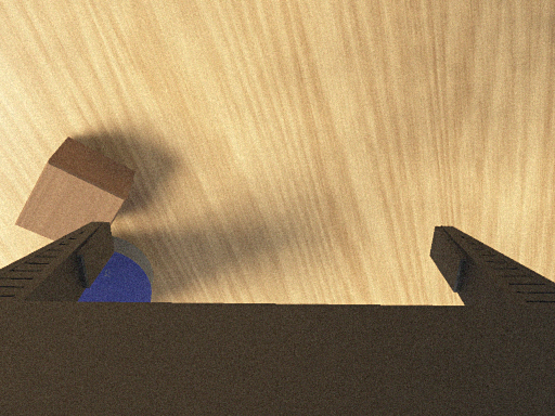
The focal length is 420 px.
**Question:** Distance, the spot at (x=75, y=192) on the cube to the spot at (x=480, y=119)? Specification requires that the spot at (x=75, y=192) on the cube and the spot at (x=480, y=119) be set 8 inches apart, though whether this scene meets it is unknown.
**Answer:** They're about 8.9 inches apart.

